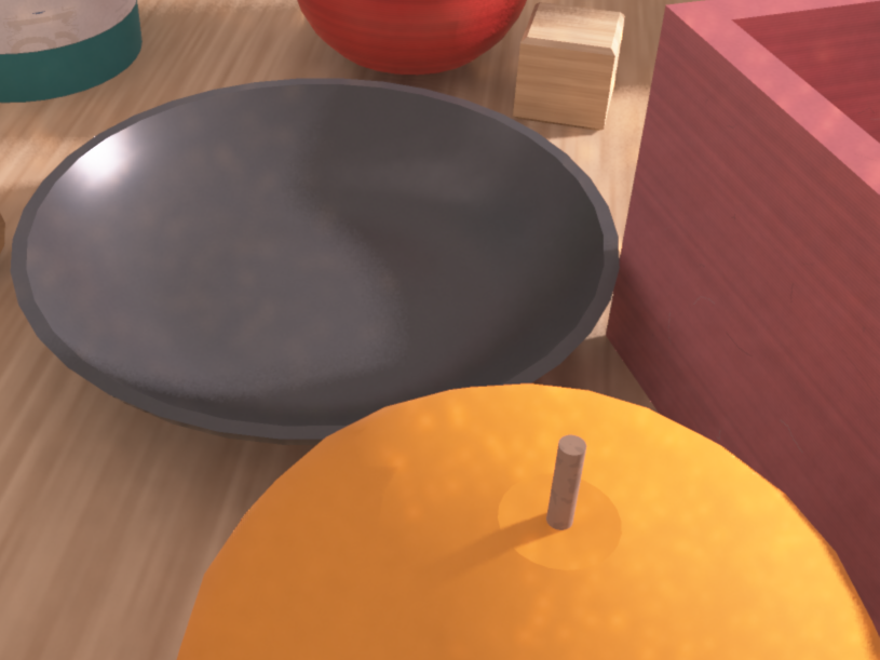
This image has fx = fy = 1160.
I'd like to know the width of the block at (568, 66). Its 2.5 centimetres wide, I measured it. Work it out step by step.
Physical size = 2.5 cm (your figure)
No estimate is needed, so the answer is 2.5 cm.
